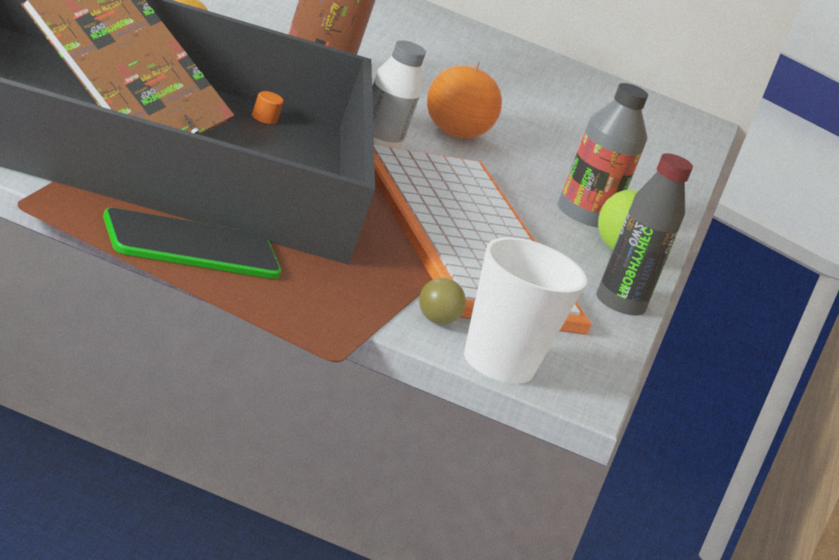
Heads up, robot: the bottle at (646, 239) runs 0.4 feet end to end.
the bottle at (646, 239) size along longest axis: 0.4 feet
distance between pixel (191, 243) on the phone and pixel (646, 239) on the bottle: 1.1 feet
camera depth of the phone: 6 feet
